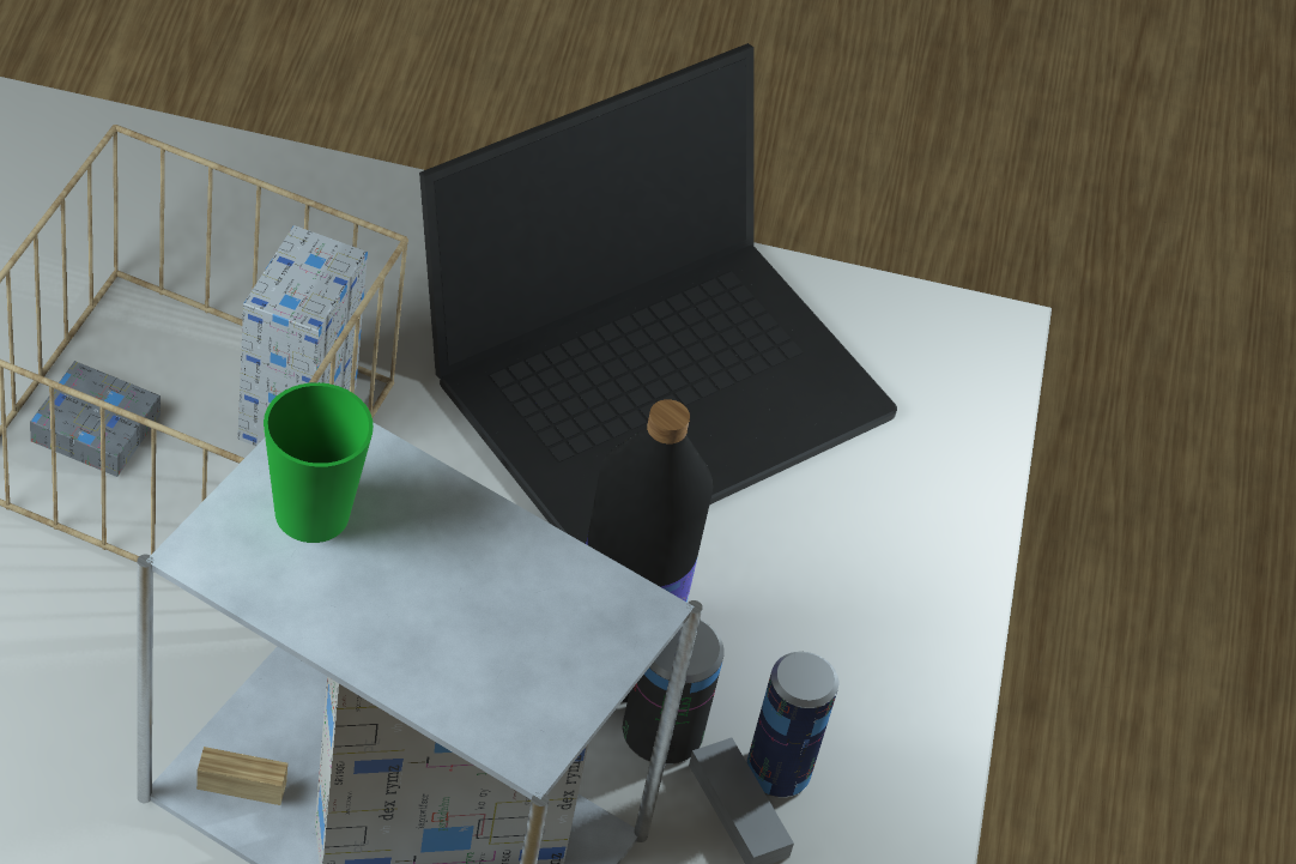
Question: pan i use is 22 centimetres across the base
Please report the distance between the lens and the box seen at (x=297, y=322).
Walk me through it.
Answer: Physical size ≈ 16.1 cm
Edge pixels: (240, 400), (340, 242)
Size in pixels = sqrt((340 - 240)^2 + (400 - 242)^2) = 187 px
Focal length ≈ 3100 px
Distance from the camera = focal length * physical size / size in pixels = 3100 * 16.1 / 187 = 266.9 cm
